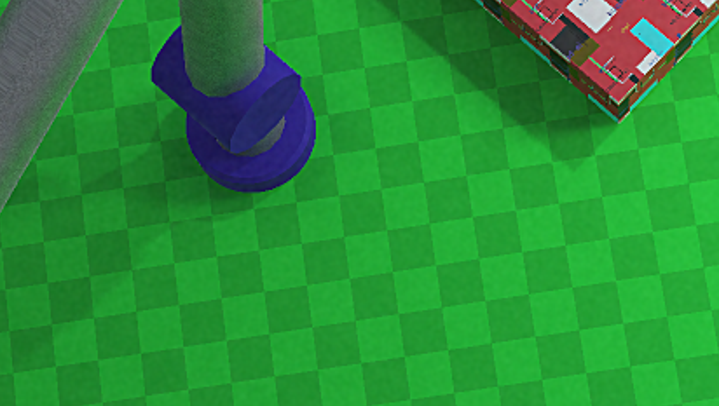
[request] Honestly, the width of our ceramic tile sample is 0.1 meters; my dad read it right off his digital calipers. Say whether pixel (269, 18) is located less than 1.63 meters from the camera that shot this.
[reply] No
